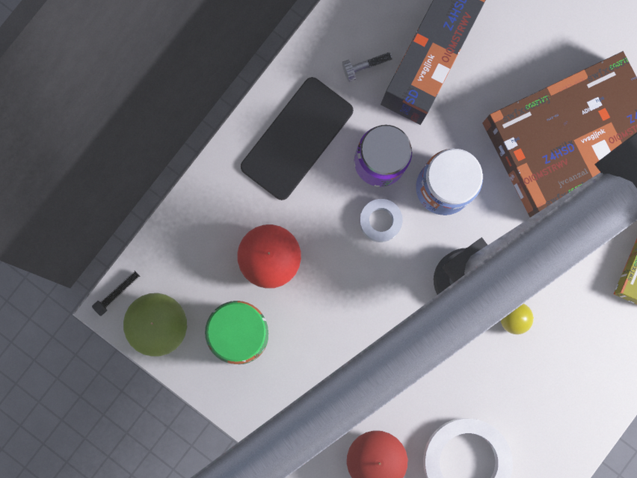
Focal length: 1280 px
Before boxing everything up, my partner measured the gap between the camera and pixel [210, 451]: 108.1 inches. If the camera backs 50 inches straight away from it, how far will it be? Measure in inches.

158.1 inches

